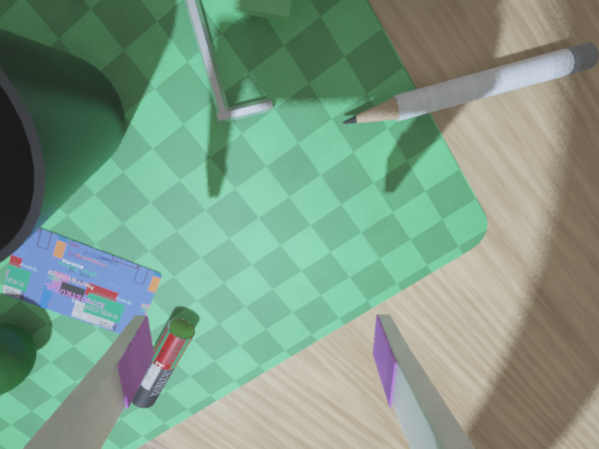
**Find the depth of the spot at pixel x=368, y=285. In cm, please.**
24.6 centimetres

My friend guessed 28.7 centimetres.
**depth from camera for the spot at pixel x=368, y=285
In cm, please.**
24.6 centimetres

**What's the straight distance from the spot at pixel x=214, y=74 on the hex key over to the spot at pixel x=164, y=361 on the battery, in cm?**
17.4 centimetres

